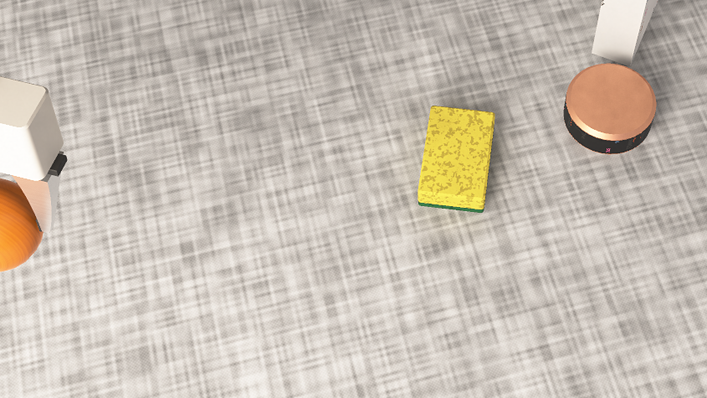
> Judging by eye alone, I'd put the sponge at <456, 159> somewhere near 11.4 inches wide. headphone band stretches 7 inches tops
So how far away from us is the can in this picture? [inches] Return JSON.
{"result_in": 44.4}
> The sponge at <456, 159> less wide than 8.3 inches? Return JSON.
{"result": true}
